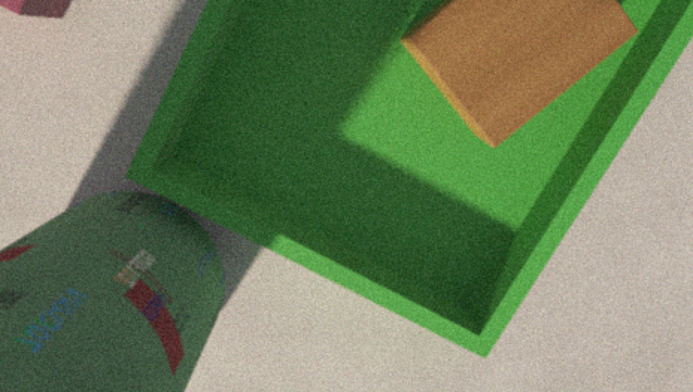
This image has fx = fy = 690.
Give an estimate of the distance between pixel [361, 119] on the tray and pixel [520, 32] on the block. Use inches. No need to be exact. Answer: 2 inches.
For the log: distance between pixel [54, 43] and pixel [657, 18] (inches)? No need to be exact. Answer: 6 inches.
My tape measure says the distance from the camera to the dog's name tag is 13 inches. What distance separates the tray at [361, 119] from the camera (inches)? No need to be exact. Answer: 7 inches.
